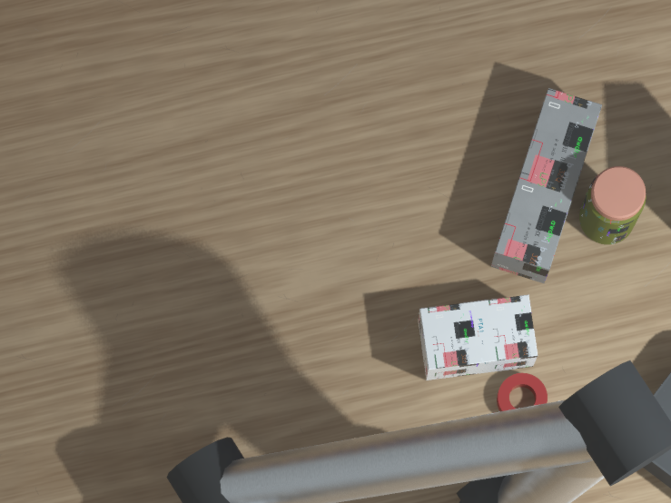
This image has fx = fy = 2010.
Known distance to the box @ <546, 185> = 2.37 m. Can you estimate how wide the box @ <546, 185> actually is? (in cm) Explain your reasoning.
Distance from the camera = 237.0 cm (from the question)
Endpoints: (519, 177), (573, 194)
Apparent span = √((573 − 519)² + (194 − 177)²) = 57 px
Actual span = distance from the camera × apparent span / focal length = 237.0 × 57 / 2010 = 6.7 cm
